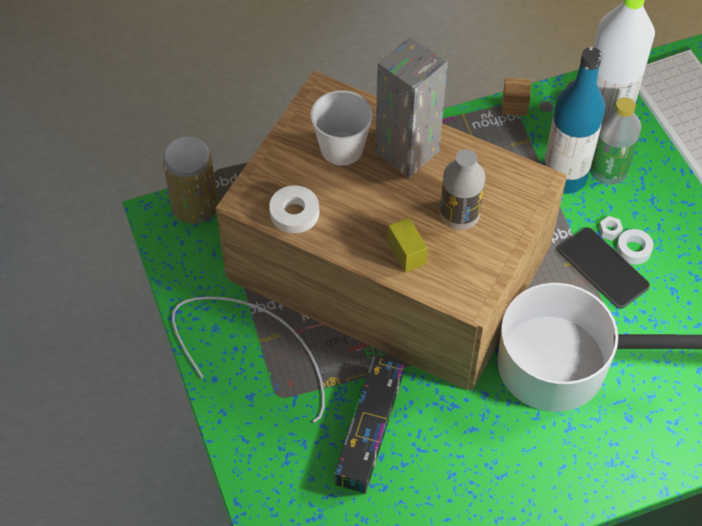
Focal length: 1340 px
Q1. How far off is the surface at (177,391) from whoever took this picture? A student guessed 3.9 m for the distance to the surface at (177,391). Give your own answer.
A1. 2.79 m.

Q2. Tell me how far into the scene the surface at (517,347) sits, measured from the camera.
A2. 2.06 m.

